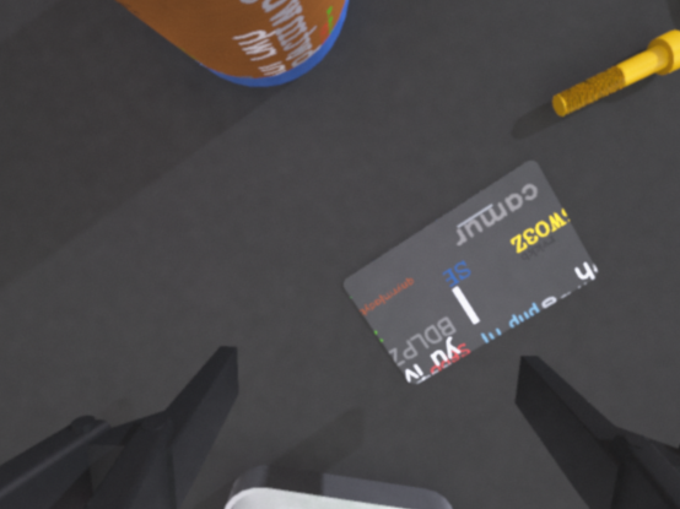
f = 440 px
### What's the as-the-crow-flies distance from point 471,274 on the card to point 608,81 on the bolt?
About 7.9 cm

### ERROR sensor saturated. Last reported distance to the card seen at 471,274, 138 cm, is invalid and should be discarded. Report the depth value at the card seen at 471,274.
About 17.3 cm

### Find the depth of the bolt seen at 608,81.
About 15.1 cm

